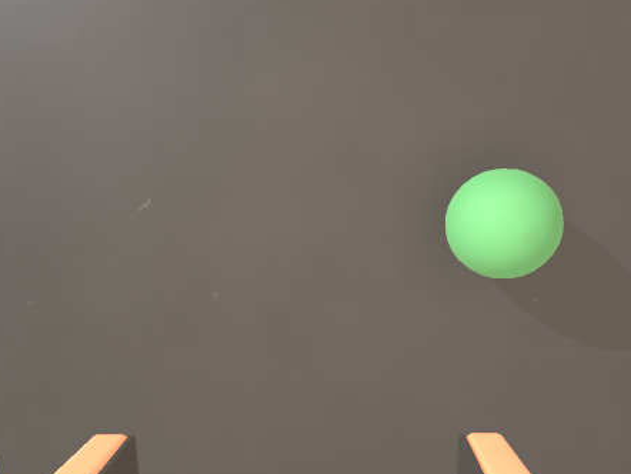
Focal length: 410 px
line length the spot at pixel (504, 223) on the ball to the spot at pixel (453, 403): 13.3 centimeters
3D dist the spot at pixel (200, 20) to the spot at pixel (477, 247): 19 centimeters
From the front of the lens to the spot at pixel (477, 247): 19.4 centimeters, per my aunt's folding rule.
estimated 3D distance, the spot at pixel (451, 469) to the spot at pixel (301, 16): 29 centimeters
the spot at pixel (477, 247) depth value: 19.4 centimeters
